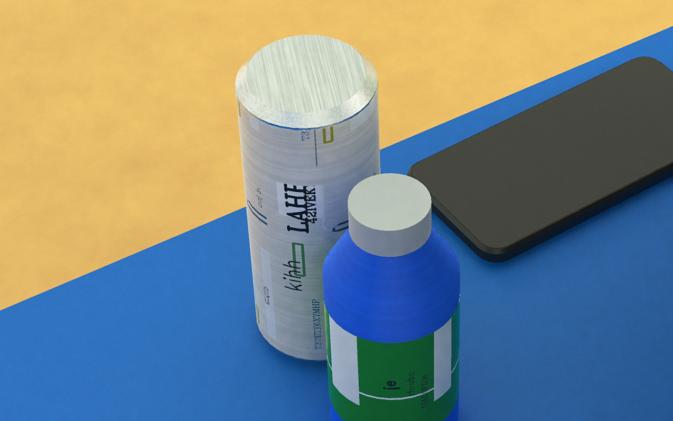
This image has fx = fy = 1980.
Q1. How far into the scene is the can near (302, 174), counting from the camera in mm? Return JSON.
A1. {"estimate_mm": 735}

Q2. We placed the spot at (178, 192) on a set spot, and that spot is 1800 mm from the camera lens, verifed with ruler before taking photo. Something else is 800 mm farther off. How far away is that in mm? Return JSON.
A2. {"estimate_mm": 2600}

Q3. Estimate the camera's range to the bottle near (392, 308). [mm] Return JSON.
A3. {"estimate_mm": 712}

